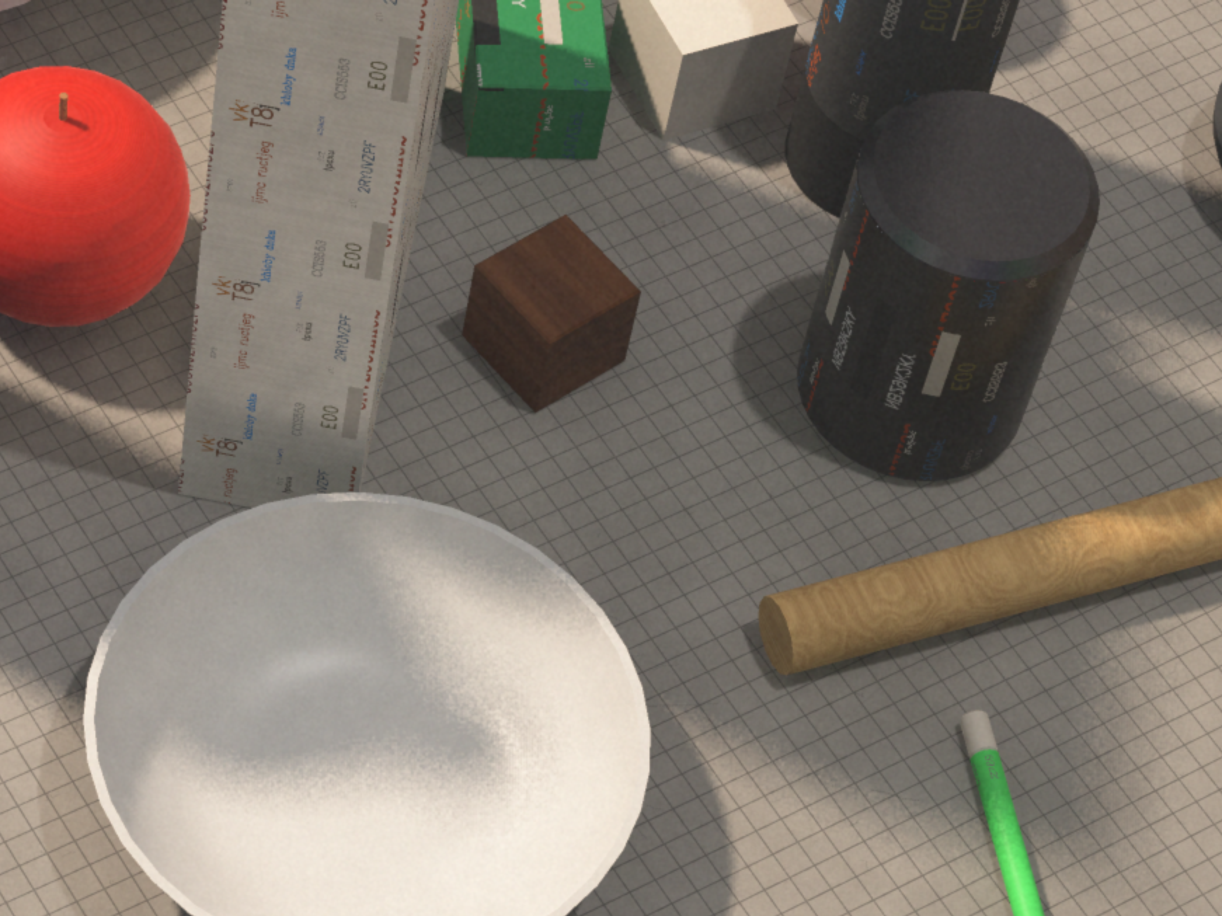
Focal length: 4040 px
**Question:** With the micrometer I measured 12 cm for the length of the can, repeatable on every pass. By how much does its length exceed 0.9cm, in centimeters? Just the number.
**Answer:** 11.1

